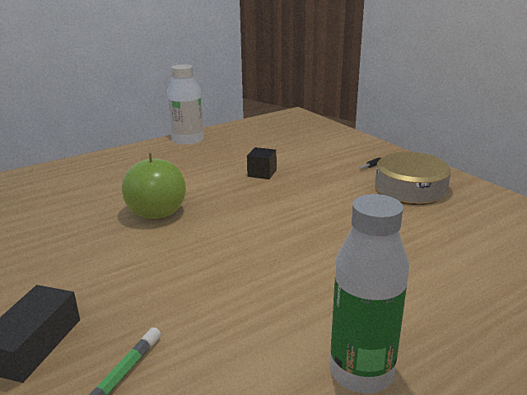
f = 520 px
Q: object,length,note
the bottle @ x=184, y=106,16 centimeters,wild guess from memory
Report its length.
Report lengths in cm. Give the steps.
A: Distance ~ 76.6 cm
Edges: (181, 64), (187, 143)
Size in pixels = sqrt((187 - 181)**2 + (143 - 64)**2) = 79 px
Physical size = distance * size in pixels / focal length = 76.6 * 79 / 520 = 11.6 cm
